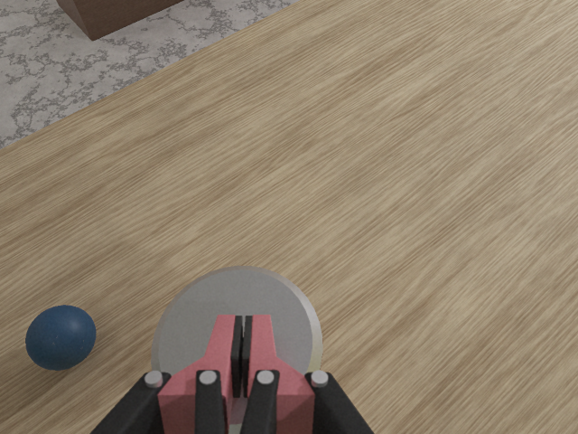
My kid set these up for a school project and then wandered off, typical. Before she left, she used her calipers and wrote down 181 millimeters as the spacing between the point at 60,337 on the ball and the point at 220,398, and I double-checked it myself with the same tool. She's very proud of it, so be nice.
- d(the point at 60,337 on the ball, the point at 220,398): 181 millimeters
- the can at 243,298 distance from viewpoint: 169 millimeters
